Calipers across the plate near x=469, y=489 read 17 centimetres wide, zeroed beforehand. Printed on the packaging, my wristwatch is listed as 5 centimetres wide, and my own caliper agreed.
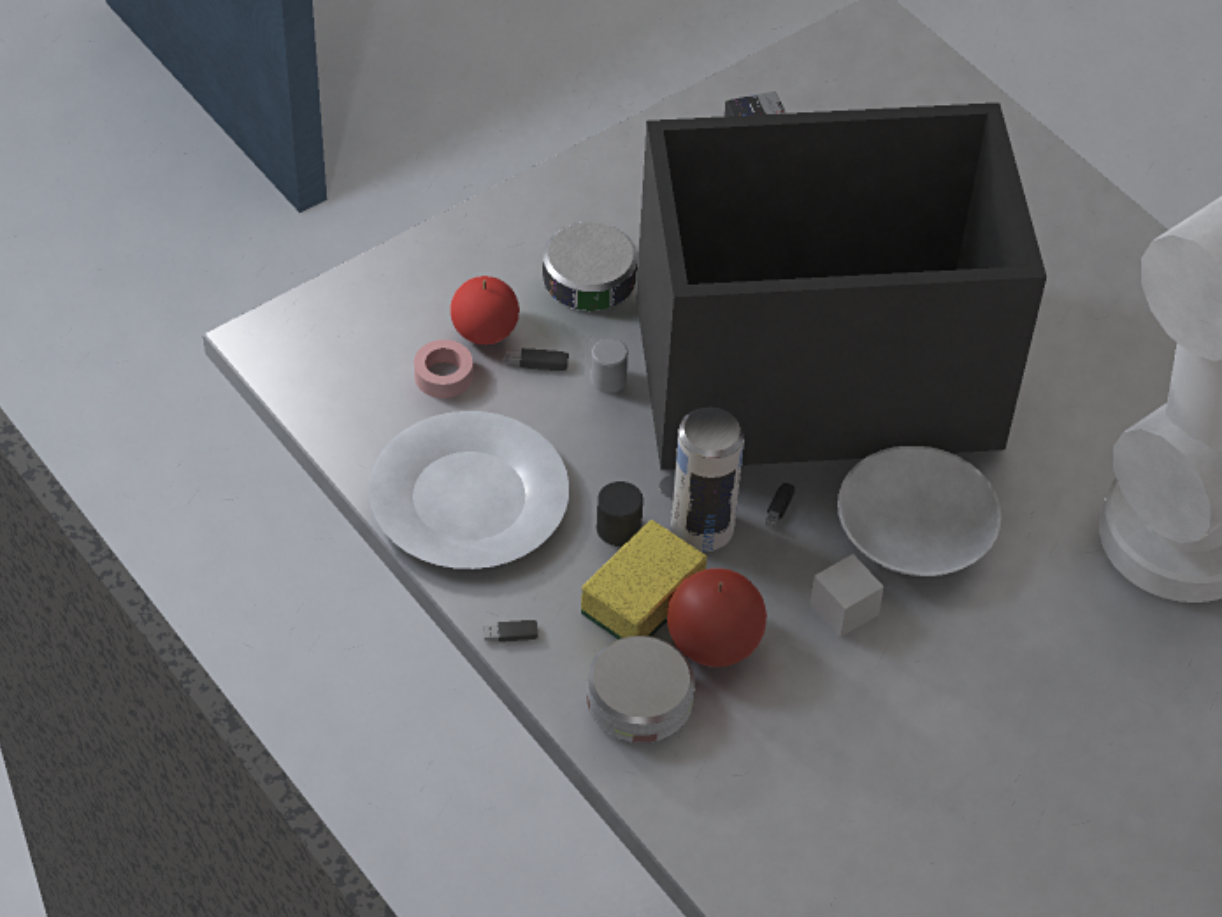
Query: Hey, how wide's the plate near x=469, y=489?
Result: 17 centimetres
